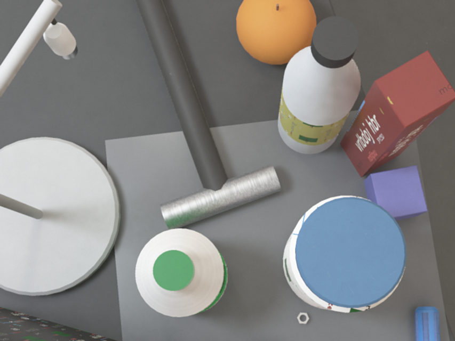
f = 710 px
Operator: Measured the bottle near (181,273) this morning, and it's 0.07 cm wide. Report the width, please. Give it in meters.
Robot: It looks closer to 0.07 metres, so I'd double-check that 0.07 cm.
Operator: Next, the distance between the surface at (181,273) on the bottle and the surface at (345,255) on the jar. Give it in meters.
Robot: roughly 0.121 metres
